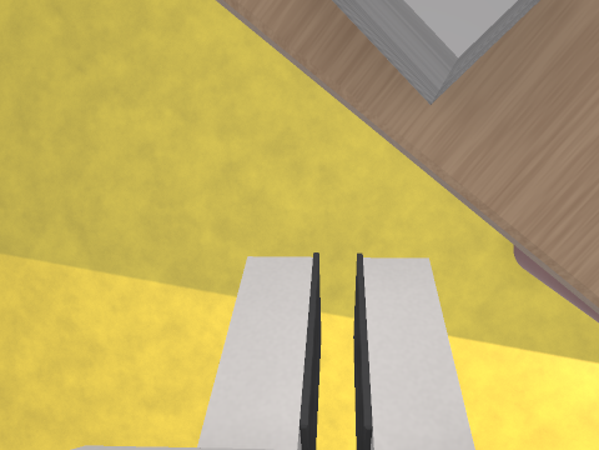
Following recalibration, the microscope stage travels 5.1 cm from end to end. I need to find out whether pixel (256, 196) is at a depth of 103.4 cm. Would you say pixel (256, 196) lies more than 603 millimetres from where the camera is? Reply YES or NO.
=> YES
